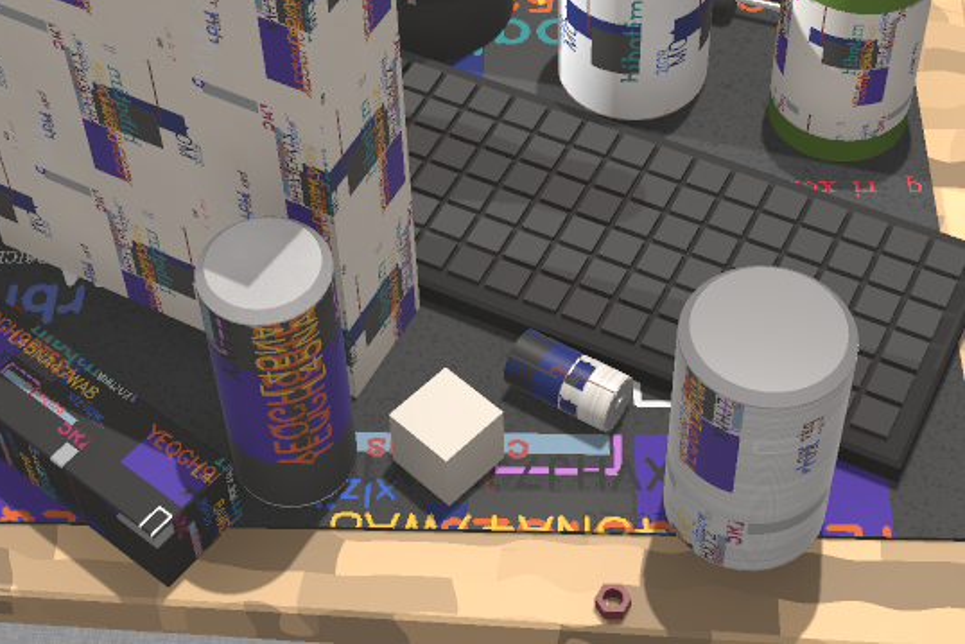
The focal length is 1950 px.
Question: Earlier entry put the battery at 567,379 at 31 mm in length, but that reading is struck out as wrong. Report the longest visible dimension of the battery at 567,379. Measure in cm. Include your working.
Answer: Distance ≈ 83.4 cm
Opposite edges: (512, 353), (625, 407)
Size in pixels = √((625 − 512)² + (407 − 353)²) = 125 px
Real size = distance × size in pixels / focal length = 83.4 × 125 / 1950 = 5.3 cm
